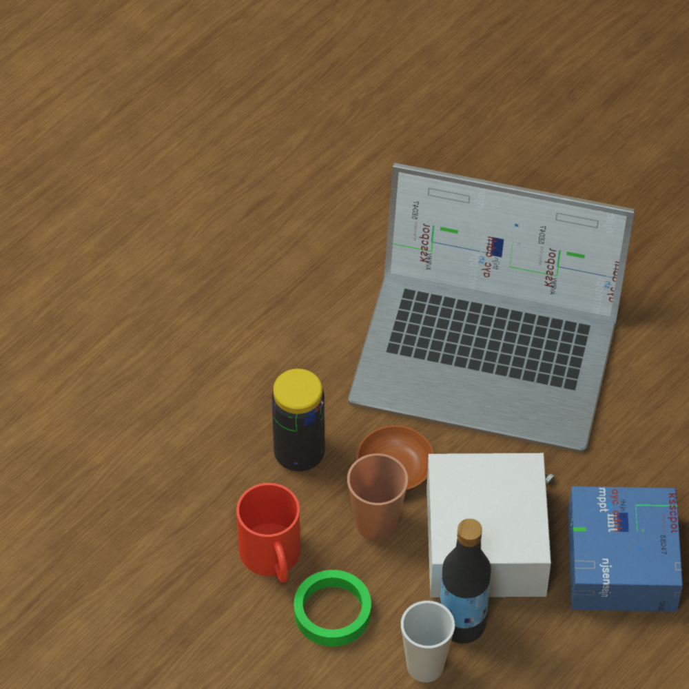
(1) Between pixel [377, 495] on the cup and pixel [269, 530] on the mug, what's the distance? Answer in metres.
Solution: It's about 0.15 meters.
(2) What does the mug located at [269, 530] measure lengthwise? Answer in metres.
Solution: 0.12 meters or so.
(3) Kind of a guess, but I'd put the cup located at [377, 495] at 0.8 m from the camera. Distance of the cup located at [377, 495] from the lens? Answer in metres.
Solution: It's 3.32 meters away.
